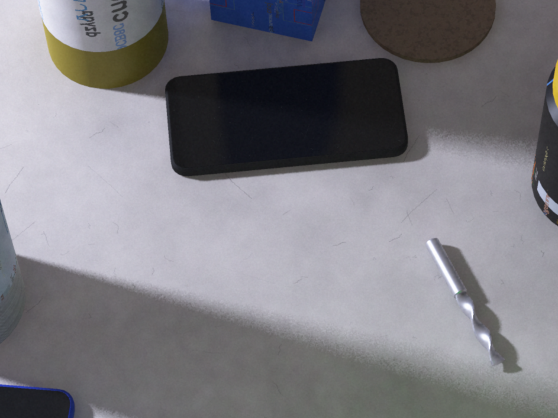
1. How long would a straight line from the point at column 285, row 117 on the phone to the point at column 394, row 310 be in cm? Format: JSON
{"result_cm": 14.3}
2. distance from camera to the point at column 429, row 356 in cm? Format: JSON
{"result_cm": 114.4}
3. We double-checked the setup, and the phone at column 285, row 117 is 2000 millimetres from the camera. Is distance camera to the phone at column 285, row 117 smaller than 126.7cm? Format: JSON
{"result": false}
